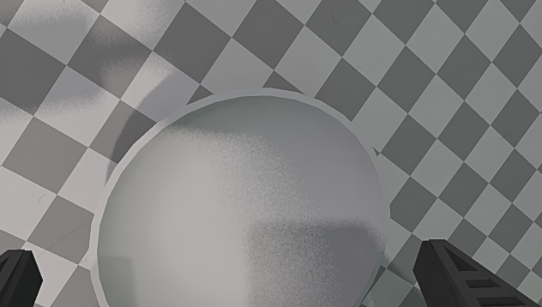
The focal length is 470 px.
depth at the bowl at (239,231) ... 0.22m.
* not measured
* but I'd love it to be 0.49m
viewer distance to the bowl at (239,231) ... 0.22m.
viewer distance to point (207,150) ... 0.21m.
